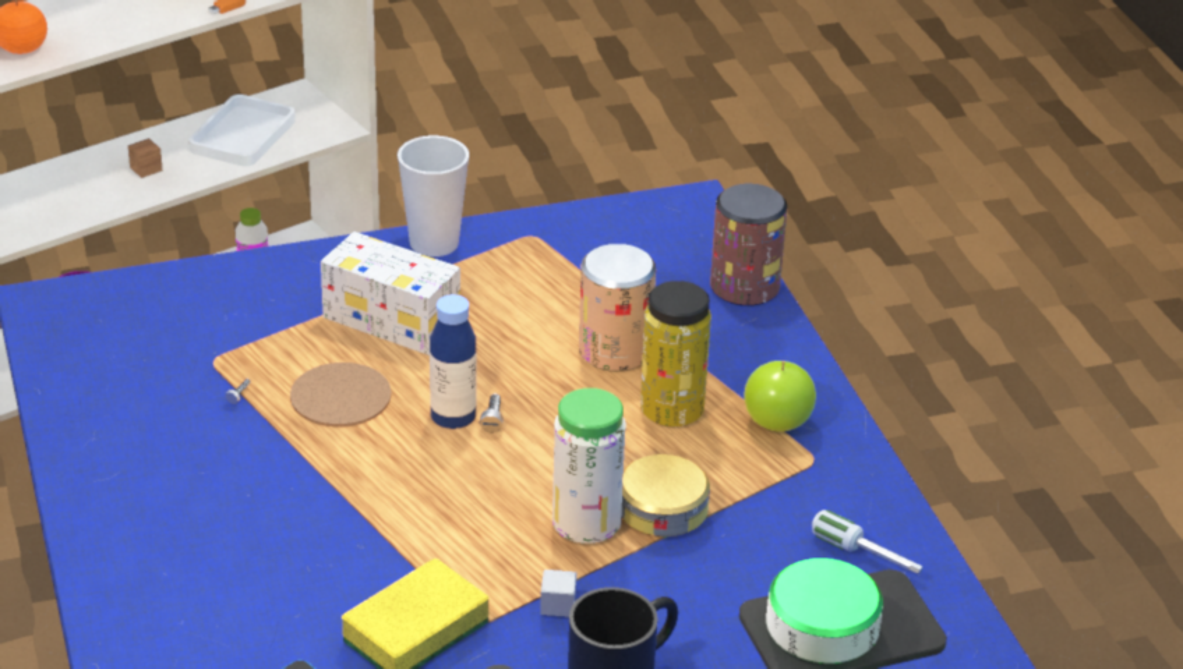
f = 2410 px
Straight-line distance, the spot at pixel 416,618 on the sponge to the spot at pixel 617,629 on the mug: 0.17 m.
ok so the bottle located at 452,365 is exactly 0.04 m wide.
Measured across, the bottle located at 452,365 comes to 0.04 m.
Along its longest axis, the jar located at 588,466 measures 0.13 m.
